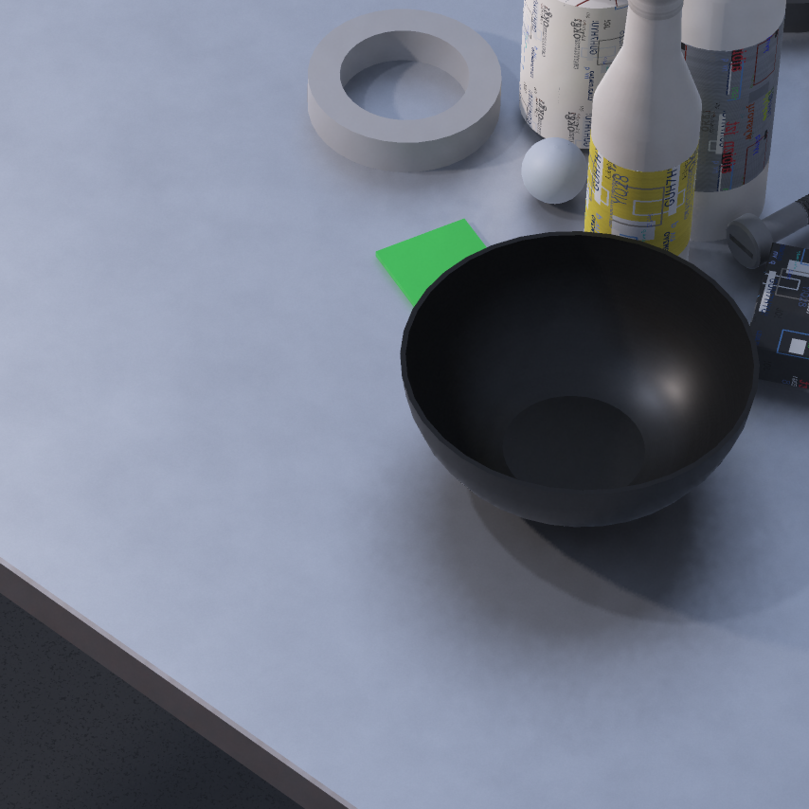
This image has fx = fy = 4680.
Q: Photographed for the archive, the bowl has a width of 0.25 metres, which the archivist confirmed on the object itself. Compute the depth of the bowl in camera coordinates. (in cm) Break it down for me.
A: Physical size ≈ 25.0 cm (your figure)
Edge pixels: (403, 378), (758, 378)
Apparent size = 758 - 403 = 355 px
Depth = focal length × physical size / apparent size = 4680 × 25.0 / 355 = 329.6 cm
